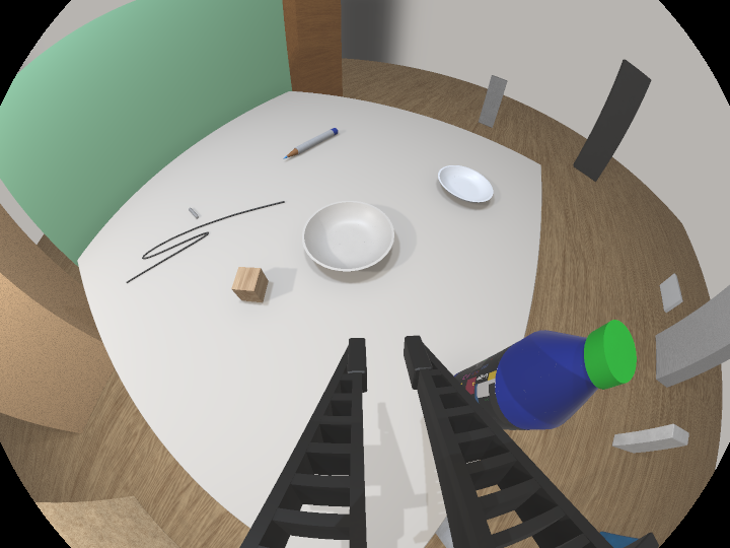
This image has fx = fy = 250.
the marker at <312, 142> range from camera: 0.44 m
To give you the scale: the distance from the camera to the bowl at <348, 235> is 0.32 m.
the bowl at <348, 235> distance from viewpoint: 0.32 m
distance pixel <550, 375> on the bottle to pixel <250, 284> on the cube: 0.27 m
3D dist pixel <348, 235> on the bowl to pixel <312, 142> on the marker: 0.25 m
